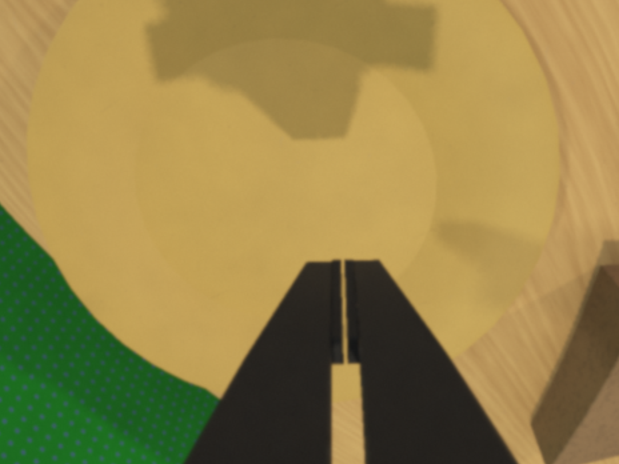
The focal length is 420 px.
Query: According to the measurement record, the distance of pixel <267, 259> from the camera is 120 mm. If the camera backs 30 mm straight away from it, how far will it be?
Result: 150 mm
